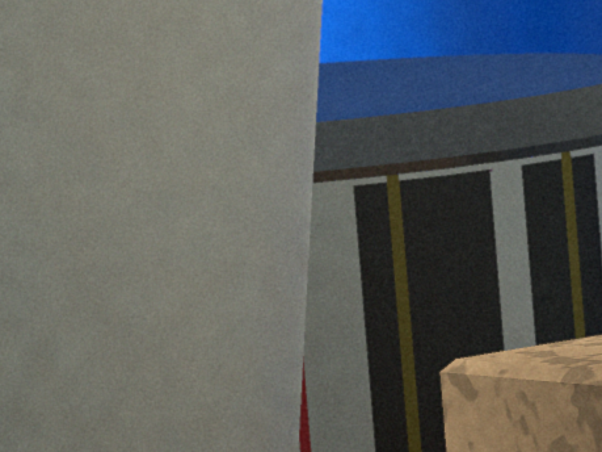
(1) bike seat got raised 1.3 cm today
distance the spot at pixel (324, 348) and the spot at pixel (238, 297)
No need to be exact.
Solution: around 6 cm
